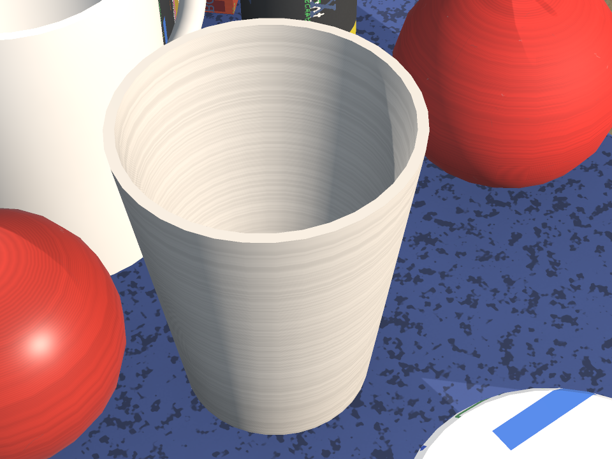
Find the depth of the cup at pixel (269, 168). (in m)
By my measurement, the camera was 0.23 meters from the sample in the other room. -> 0.375 meters
